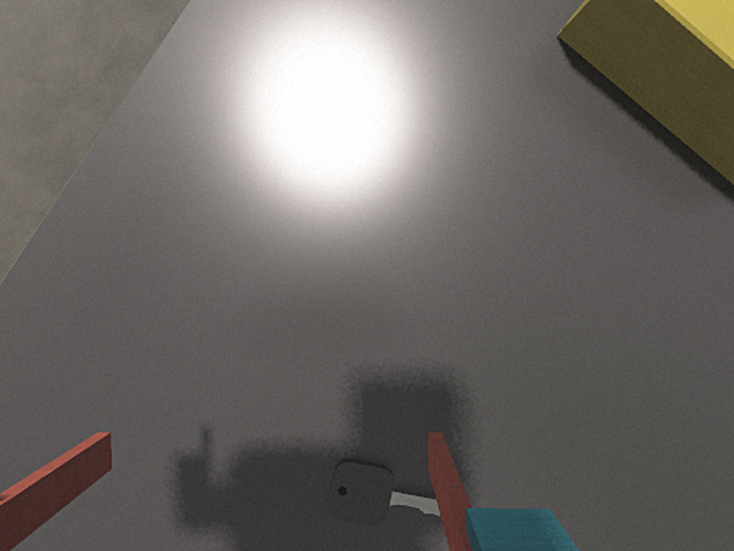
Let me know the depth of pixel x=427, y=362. roughly 6.5 inches
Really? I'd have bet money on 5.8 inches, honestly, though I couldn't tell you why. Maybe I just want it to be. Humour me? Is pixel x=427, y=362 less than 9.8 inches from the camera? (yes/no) yes
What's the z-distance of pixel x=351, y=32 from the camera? roughly 6.1 inches
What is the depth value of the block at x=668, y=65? roughly 5.3 inches
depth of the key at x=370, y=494 roughly 6.5 inches
